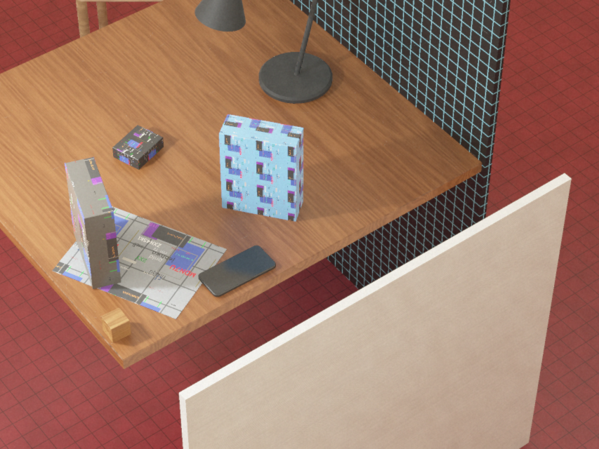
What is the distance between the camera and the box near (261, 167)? I'd say 3.52 meters.
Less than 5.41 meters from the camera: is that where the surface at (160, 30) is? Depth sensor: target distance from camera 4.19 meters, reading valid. Yes
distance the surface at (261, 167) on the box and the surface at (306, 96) Straight line: 0.4 meters.
